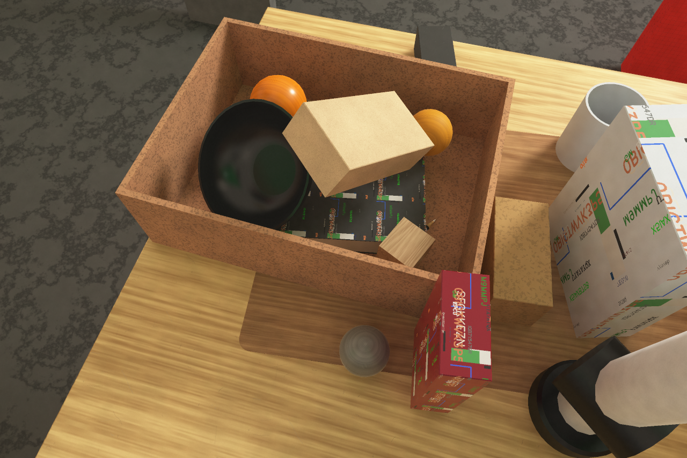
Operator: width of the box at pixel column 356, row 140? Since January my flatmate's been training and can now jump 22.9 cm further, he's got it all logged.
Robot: 9.6 cm
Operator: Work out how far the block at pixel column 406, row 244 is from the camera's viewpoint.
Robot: 55.9 cm
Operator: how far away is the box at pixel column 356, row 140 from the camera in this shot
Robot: 49.5 cm
